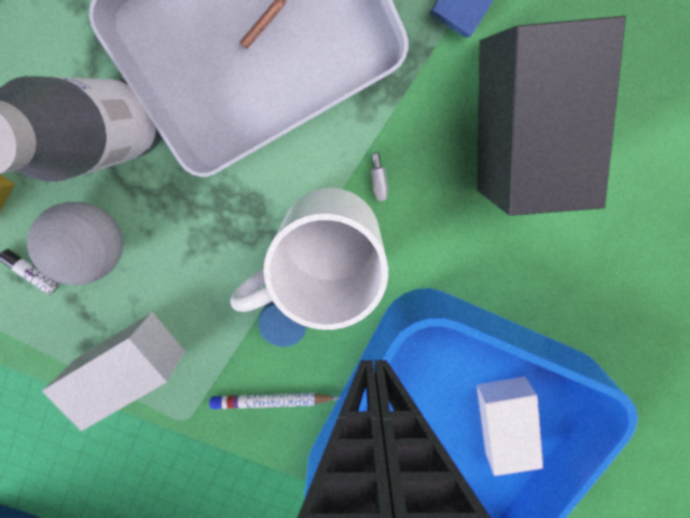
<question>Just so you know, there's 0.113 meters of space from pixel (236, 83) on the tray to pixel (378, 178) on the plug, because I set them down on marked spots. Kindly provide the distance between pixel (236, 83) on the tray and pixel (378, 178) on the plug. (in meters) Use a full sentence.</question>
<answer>A string stretched from pixel (236, 83) on the tray to pixel (378, 178) on the plug would measure 0.113 meters.</answer>
